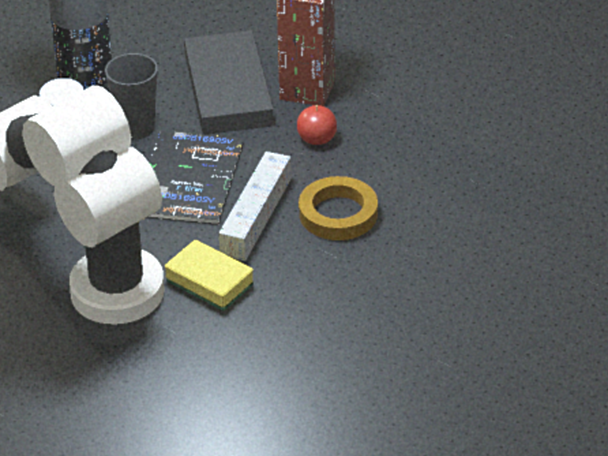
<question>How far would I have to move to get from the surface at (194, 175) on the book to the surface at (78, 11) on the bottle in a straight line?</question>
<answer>Roughly 0.3 meters.</answer>
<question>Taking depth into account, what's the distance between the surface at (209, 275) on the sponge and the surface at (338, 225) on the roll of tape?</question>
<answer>It comes to 0.21 meters.</answer>
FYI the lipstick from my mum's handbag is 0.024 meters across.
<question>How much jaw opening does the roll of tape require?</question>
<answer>I'd estimate 0.11 meters.</answer>
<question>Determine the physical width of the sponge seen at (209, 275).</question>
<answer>Probably around 0.08 meters.</answer>
